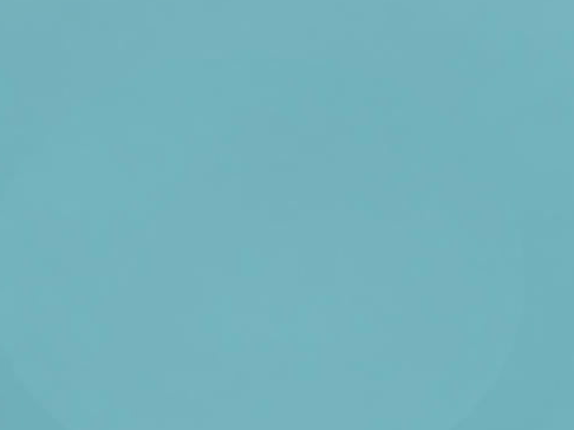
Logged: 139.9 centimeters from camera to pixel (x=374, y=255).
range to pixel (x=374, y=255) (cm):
139.9
